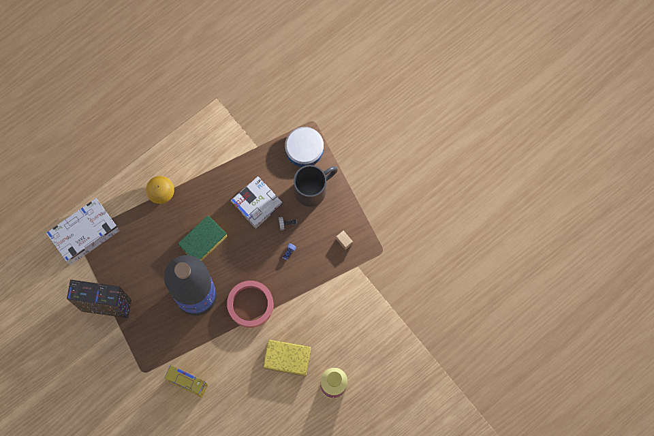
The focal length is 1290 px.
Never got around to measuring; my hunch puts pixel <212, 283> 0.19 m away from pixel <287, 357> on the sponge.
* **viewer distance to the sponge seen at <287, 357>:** 2.73 m
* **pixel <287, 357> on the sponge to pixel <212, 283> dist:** 0.23 m
